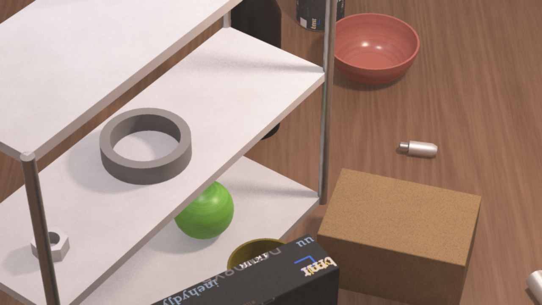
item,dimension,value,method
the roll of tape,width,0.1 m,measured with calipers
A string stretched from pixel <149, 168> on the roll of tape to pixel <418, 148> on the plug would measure 0.51 m.
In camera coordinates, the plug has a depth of 1.69 m.
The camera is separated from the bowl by 1.87 m.
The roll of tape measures 0.1 m across.
